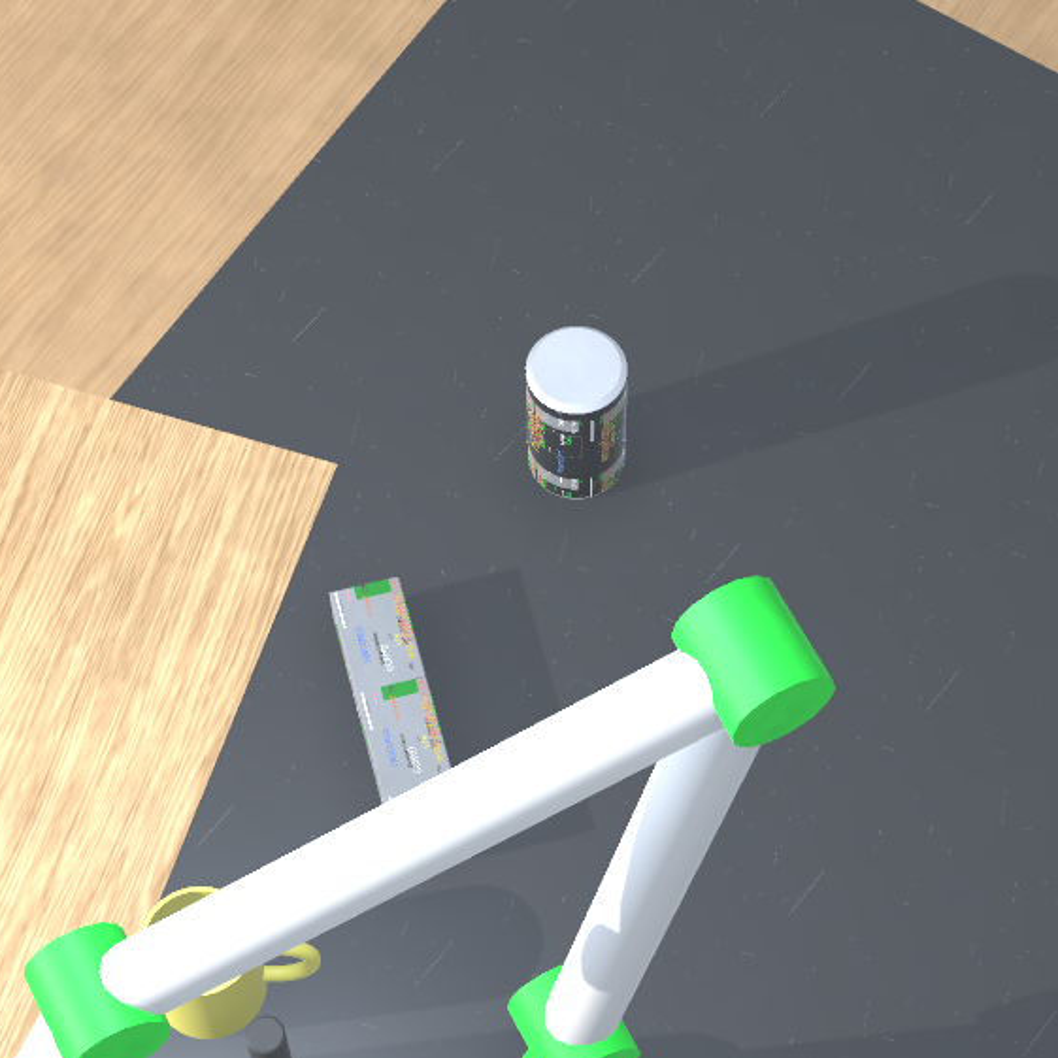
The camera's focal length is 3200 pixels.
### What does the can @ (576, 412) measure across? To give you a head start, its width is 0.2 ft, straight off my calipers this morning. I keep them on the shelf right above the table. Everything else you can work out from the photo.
0.2 ft

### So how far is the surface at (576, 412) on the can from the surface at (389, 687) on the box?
Roughly 0.7 ft

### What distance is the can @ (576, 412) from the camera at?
Roughly 6.5 ft

